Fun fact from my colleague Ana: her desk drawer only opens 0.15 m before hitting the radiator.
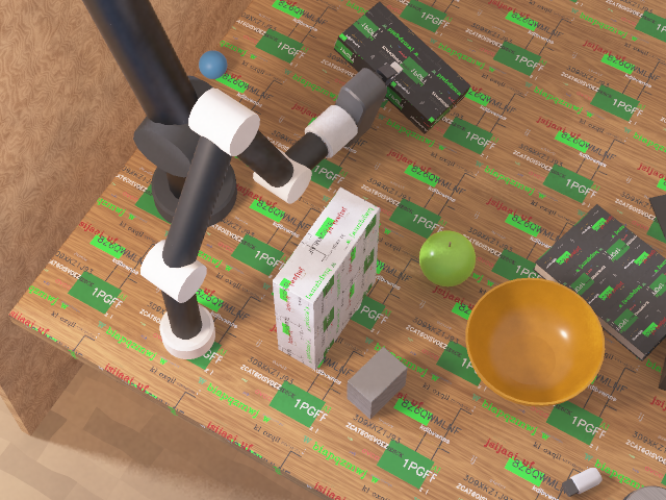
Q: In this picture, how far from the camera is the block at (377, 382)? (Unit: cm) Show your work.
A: Actual span ≈ 8.3 cm
Edge pixels: (354, 404), (399, 361)
Span in the image = √((399 - 354)² + (404 - 361)²) = 62 px
Focal length ≈ 1280 px
Distance = focal length · actual span / span in the image = 1280 · 8.3 / 62 = 171.4 cm
